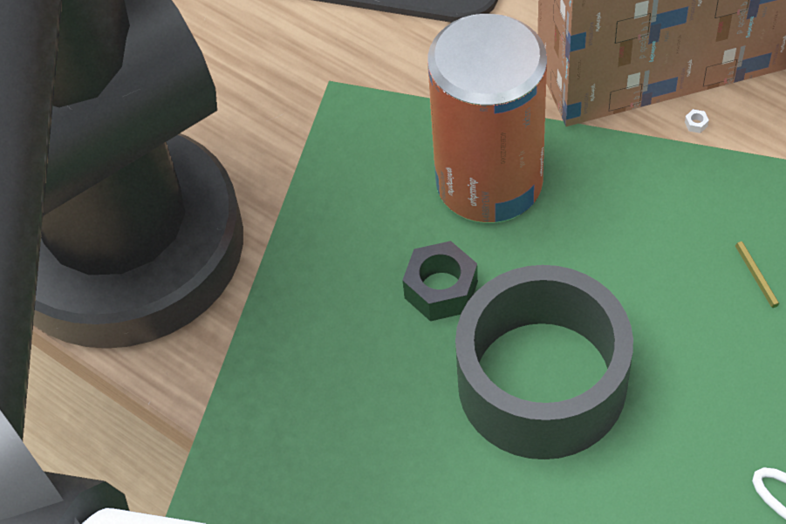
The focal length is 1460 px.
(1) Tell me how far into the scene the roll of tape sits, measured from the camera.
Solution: 83.1 cm
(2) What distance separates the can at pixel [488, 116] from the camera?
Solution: 79.7 cm
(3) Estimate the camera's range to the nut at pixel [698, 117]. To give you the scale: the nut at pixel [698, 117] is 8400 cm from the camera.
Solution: About 93.3 cm, going by the photo. Is 8400 cm a typo?
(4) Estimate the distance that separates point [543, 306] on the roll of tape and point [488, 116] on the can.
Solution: 11.6 cm
